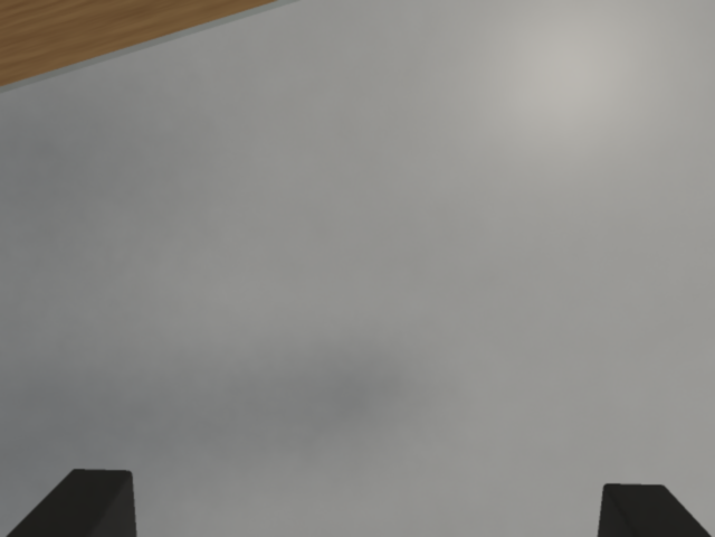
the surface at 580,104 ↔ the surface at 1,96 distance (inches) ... 6.2
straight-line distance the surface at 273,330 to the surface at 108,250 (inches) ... 2.1
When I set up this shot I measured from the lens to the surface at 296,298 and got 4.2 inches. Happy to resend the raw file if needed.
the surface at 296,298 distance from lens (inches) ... 4.2
